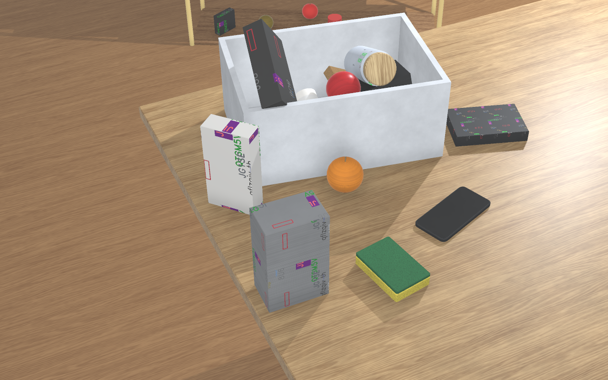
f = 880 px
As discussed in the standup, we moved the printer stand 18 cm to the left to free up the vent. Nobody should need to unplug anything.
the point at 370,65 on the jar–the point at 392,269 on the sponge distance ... 39 cm
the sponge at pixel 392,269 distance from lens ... 142 cm
